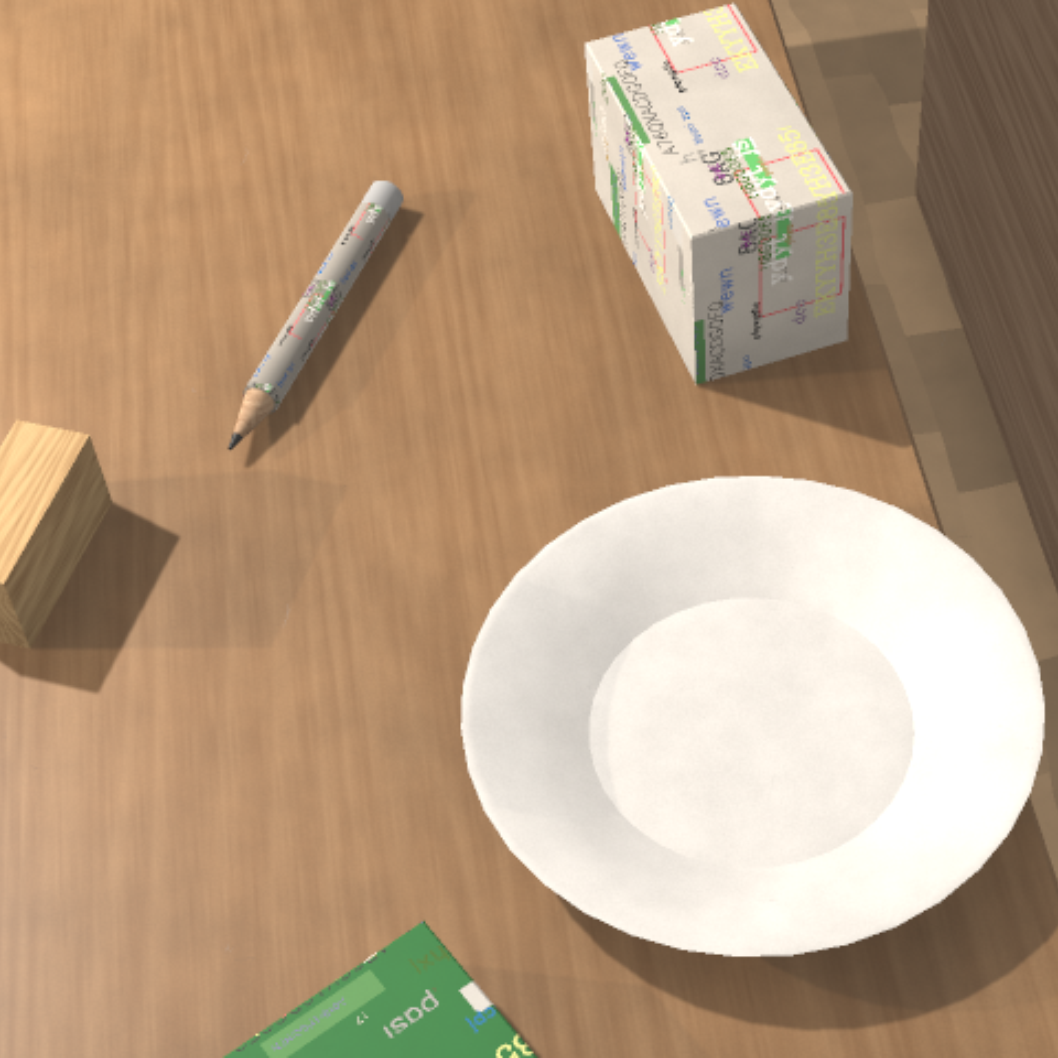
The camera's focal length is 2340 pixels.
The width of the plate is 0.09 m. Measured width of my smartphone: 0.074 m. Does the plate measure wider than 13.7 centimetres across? No
